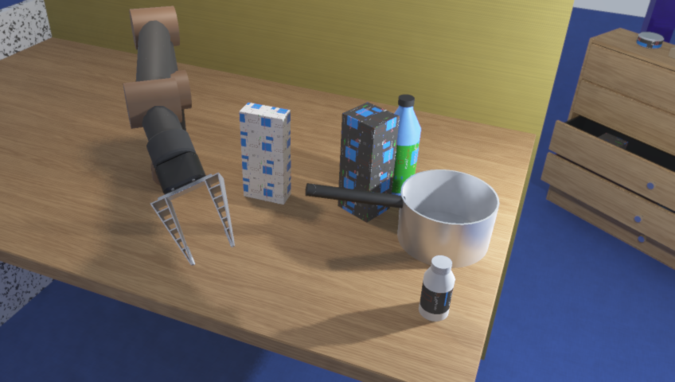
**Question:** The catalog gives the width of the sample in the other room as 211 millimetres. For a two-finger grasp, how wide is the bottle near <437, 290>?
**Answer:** About 46 millimetres

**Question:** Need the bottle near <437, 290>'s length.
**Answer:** About 106 millimetres

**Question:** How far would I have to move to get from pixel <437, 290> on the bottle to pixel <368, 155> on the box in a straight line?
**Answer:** About 283 millimetres

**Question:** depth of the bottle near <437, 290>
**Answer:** About 931 millimetres

